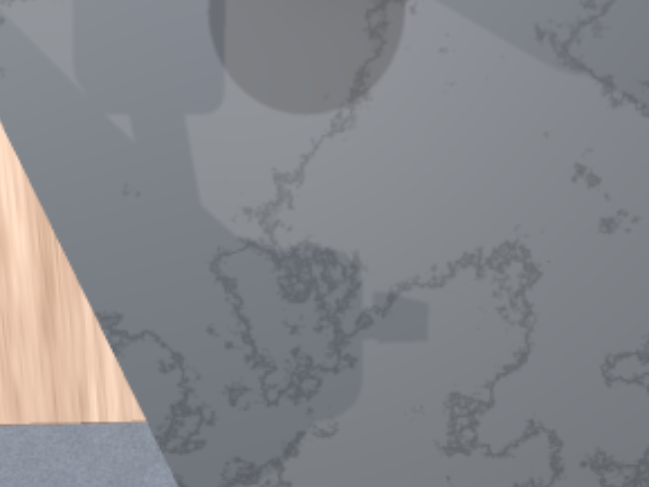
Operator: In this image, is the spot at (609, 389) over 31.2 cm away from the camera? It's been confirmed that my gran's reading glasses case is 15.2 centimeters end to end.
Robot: Yes.
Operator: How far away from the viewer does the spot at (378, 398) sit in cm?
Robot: ~35.7 cm.
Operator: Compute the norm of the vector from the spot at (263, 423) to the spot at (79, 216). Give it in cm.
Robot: ~13.8 cm.
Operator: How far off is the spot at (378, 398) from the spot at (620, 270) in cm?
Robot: ~13.5 cm.
